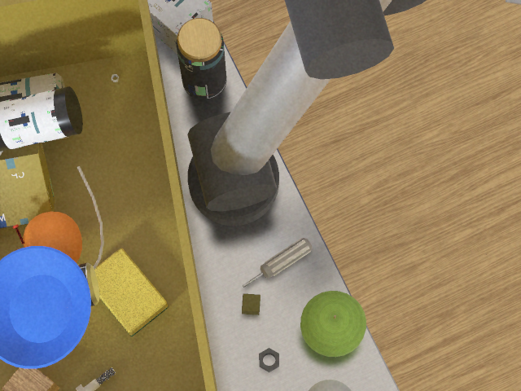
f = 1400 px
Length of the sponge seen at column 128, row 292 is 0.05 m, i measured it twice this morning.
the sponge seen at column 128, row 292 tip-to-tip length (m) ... 0.05
